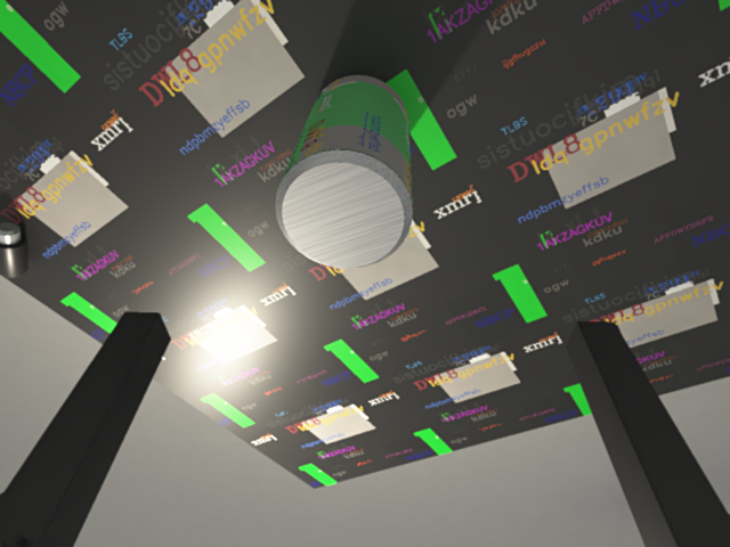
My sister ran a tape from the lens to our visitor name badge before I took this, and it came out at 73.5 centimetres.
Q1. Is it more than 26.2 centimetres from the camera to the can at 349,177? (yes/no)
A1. No

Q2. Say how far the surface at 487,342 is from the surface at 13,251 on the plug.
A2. It's about 42.7 centimetres.

